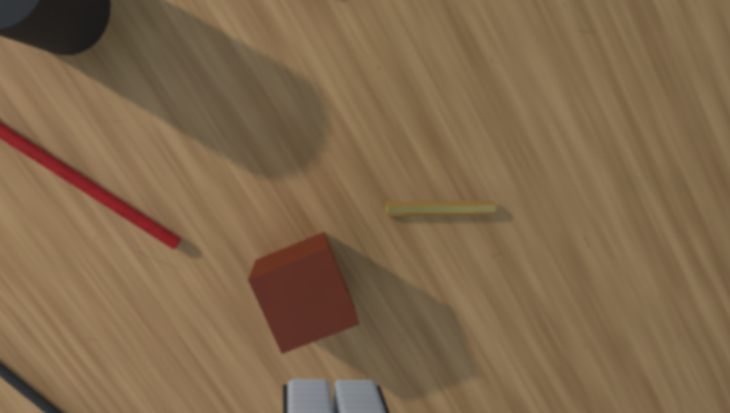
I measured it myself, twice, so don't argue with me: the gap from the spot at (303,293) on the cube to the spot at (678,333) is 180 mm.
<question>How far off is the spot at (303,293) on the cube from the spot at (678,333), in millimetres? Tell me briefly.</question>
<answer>180 millimeters</answer>
